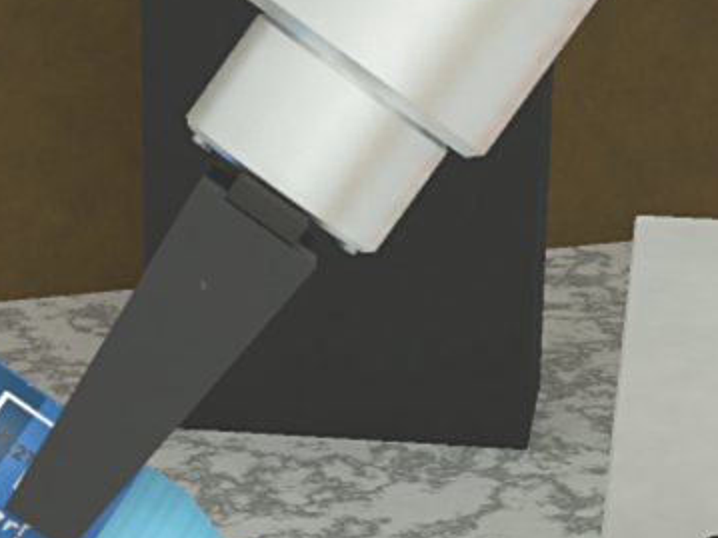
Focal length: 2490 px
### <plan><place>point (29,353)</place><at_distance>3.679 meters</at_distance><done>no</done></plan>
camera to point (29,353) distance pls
4.091 meters

